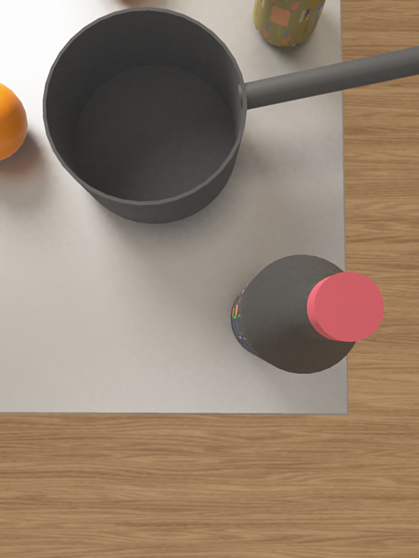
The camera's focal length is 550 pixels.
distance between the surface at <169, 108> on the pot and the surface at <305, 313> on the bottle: 355 millimetres
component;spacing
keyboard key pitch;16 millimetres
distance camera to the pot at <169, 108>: 549 millimetres
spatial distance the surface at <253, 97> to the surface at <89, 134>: 180 millimetres
